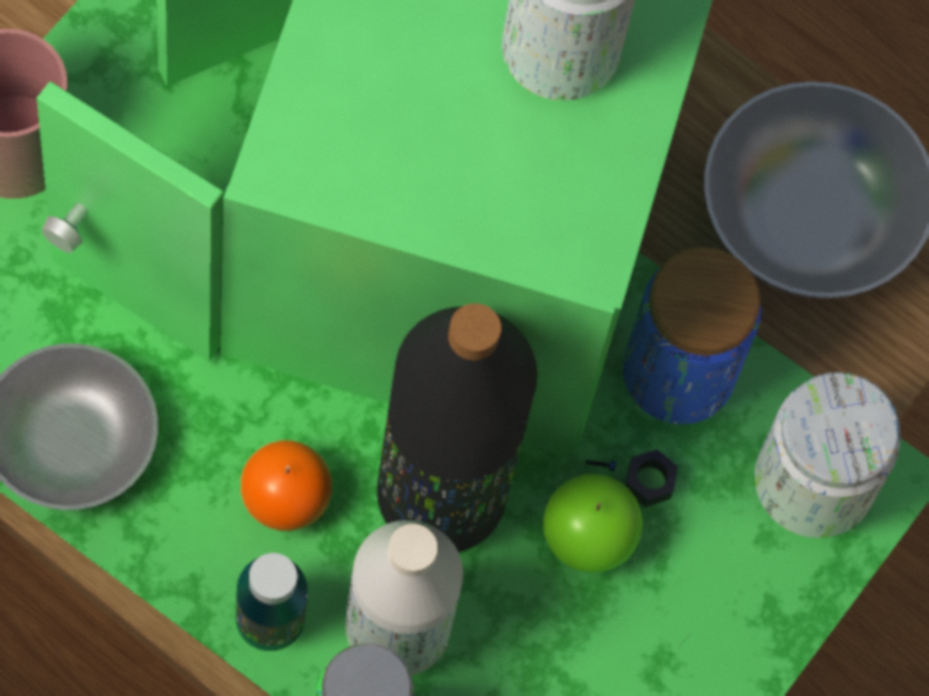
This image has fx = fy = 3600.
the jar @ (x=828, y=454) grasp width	0.08 m.
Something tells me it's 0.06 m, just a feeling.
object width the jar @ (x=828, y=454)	0.08 m.
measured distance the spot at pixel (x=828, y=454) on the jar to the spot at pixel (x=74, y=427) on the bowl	0.5 m.
